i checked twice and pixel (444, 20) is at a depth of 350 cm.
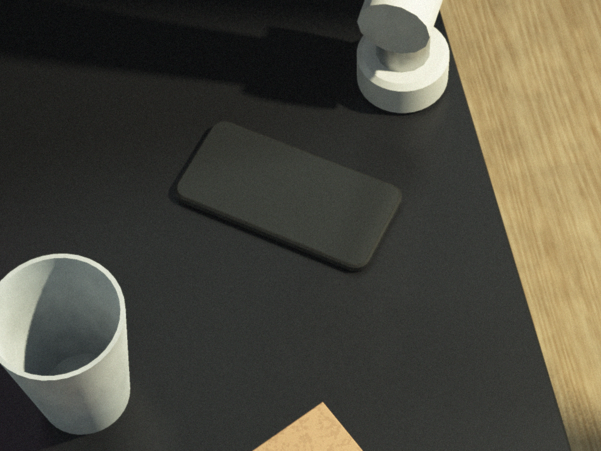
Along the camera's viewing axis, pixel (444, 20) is 350 cm out.
